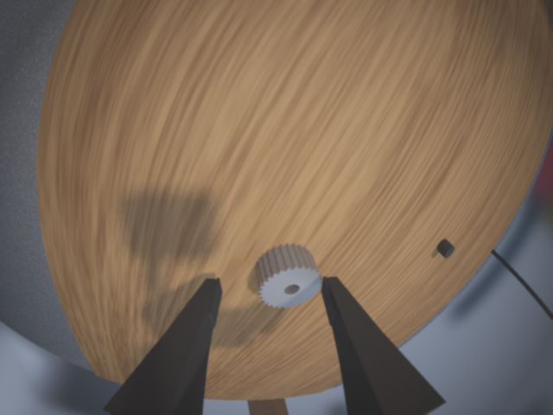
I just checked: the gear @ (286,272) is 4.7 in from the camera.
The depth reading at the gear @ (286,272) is 4.7 in.
